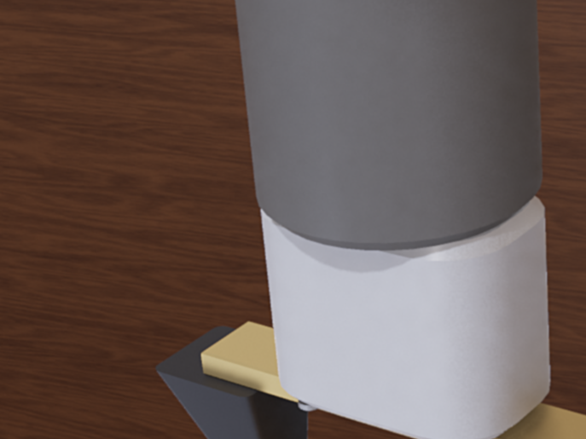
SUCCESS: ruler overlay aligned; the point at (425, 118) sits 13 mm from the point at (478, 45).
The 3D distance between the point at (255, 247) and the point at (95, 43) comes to 379 mm.
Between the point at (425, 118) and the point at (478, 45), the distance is 13 mm.
